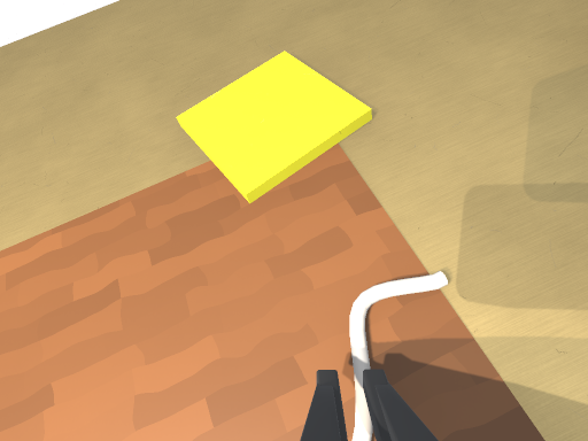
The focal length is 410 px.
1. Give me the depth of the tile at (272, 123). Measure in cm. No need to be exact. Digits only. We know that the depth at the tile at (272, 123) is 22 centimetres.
22
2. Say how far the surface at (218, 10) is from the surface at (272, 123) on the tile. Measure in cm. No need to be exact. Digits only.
15
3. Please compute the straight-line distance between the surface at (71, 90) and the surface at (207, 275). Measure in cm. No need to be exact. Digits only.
20
